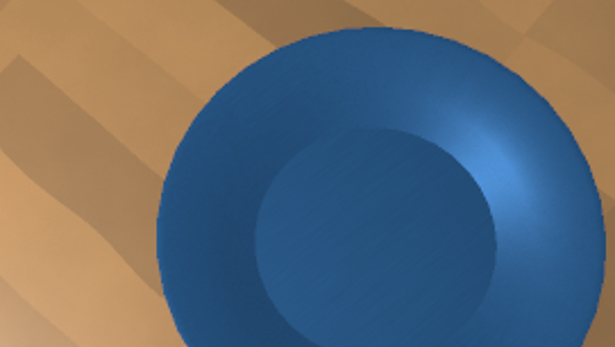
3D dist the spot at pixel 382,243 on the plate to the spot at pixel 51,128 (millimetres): 146
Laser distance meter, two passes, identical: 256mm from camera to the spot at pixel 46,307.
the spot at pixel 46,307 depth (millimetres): 256
